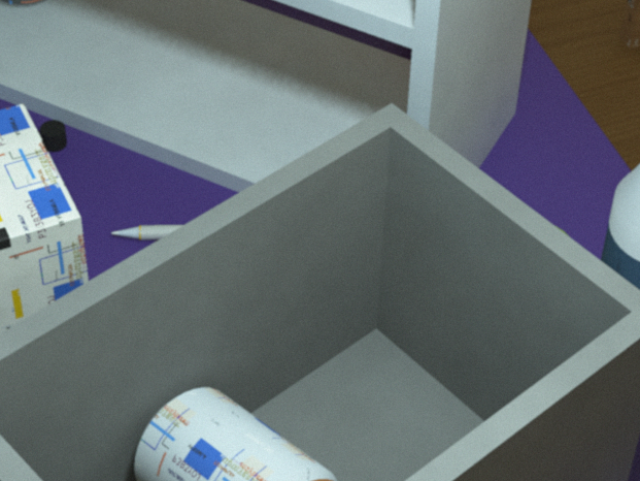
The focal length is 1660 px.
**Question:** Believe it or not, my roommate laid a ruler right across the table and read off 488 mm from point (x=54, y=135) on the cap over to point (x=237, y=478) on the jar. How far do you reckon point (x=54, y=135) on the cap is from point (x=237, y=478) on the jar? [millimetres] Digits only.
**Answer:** 488

